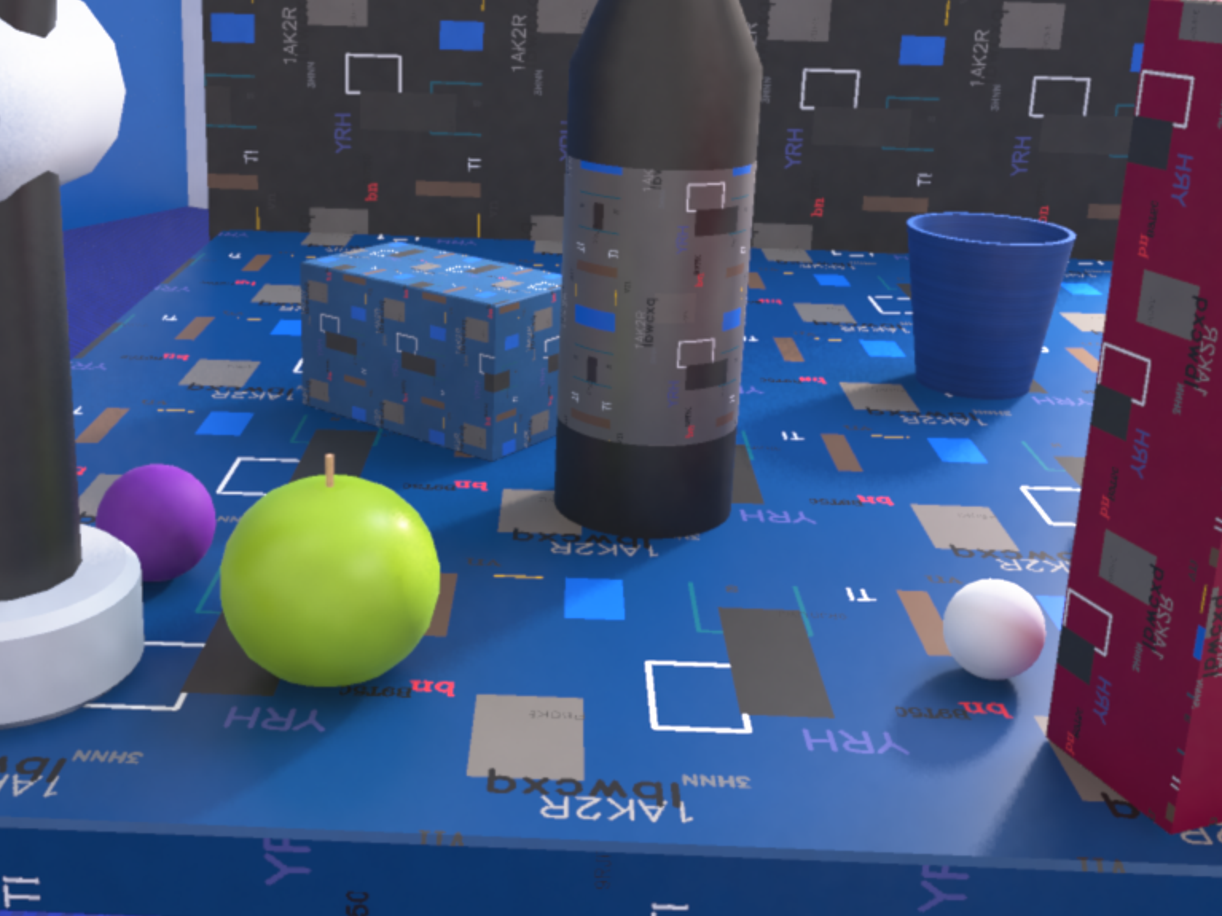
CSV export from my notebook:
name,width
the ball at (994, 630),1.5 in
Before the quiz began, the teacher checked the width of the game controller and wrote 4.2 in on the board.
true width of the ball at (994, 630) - 1.5 in
